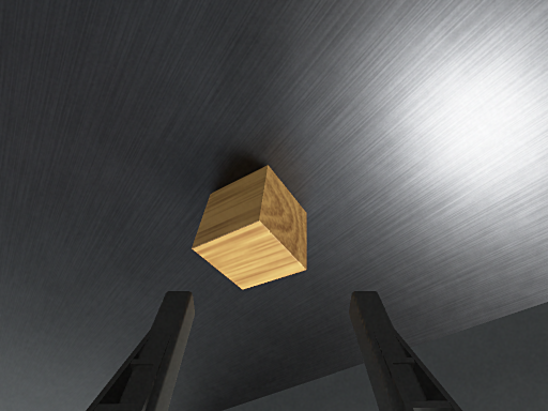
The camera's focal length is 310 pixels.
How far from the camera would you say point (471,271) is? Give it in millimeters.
201 mm
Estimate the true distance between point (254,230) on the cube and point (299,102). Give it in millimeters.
58 mm
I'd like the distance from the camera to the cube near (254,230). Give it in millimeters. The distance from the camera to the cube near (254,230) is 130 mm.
130 mm
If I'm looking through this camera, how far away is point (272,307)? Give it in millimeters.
248 mm
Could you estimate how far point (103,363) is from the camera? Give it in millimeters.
371 mm
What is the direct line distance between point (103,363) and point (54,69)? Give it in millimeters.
360 mm
